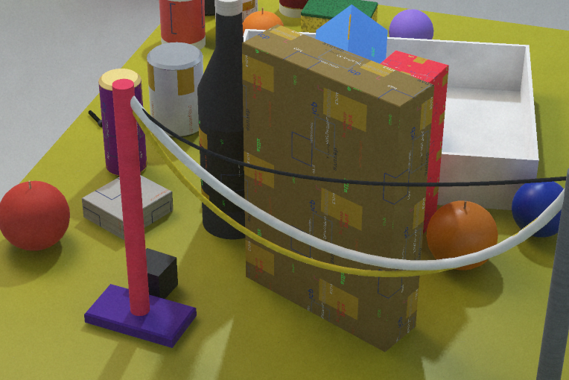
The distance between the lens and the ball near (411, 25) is 1.9 m.
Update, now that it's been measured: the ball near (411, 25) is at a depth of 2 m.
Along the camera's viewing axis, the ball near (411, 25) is 2 m out.
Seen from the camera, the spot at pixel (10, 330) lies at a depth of 1.5 m.
